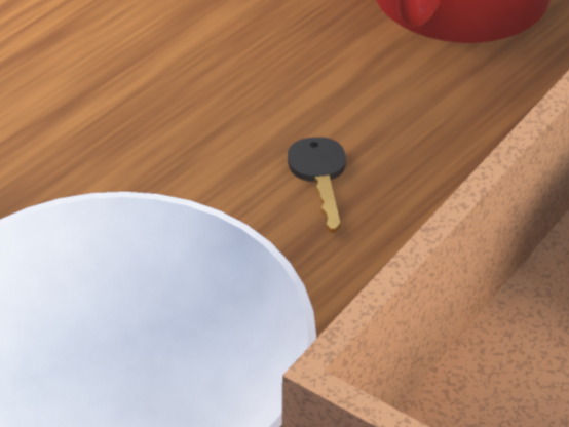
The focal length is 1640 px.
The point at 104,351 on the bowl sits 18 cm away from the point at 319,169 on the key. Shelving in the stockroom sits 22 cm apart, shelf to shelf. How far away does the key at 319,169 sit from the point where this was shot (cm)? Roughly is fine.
94

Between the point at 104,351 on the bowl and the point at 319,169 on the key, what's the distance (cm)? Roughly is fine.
18

